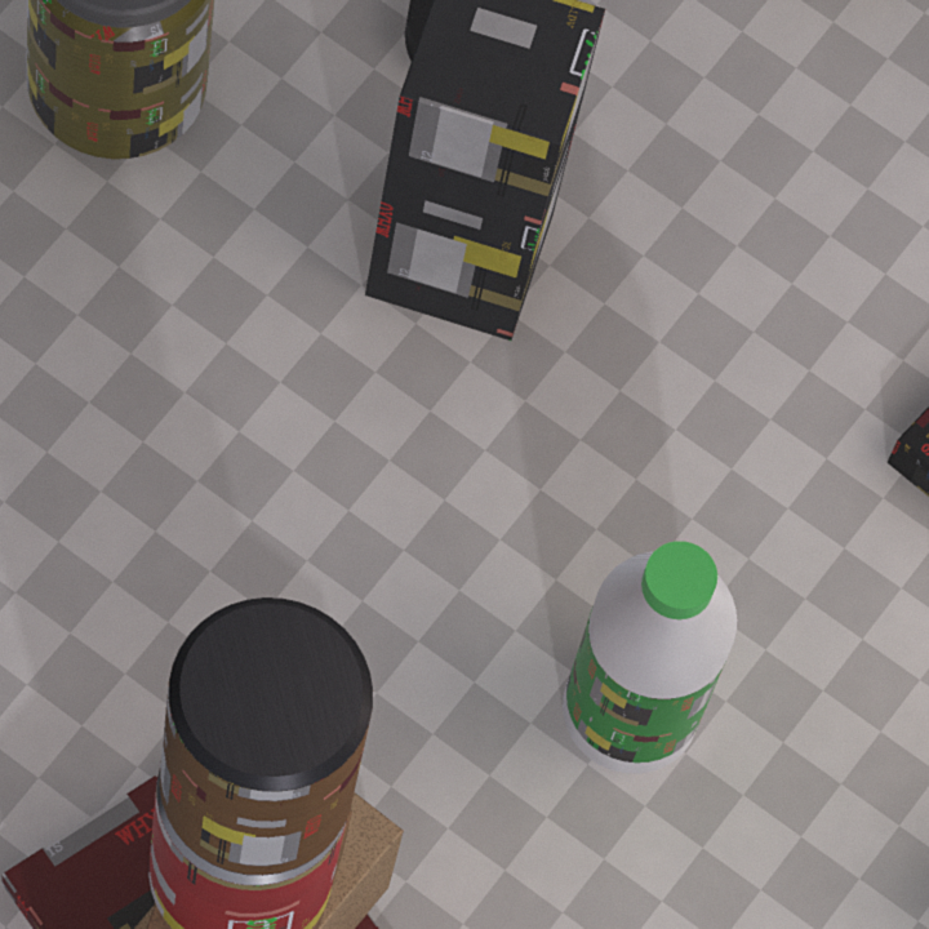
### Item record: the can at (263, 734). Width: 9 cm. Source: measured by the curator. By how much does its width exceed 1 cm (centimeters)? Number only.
8

